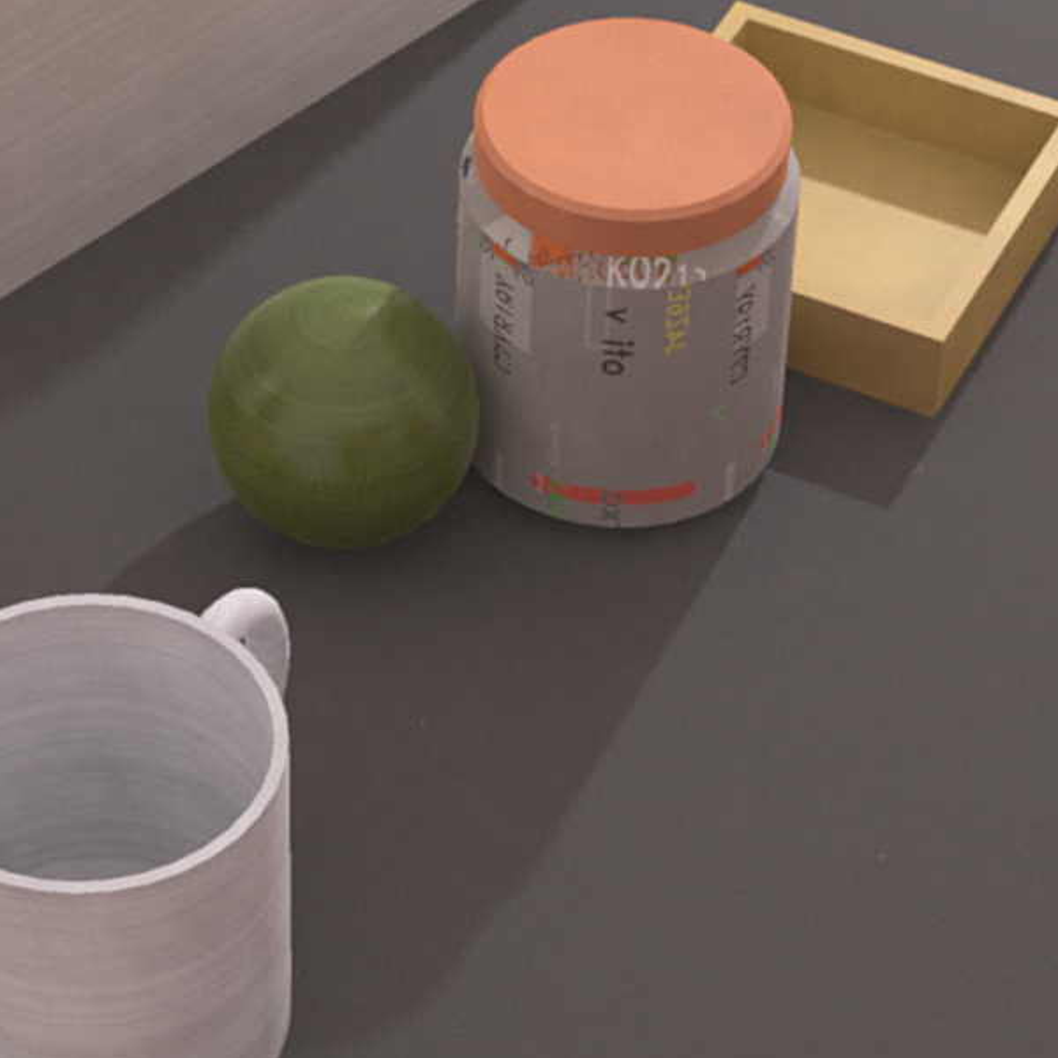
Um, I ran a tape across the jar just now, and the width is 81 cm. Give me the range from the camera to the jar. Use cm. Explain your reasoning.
81 cm can't be right, so I'll go by the picture.
Physical span ~ 8.1 cm
Edges: (456, 268), (793, 277)
Span in pixels = sqrt((793 - 456)**2 + (277 - 268)**2) = 337 px
Focal length ~ 4770 px
Distance from the camera = focal length * physical span / span in pixels = 4770 * 8.1 / 337 = 114.6 cm
